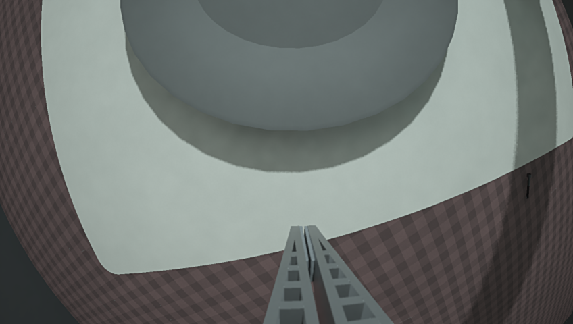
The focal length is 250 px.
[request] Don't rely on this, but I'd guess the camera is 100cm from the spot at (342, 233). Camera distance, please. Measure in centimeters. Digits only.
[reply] 17.2
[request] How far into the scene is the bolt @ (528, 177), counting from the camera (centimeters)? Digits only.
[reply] 16.1
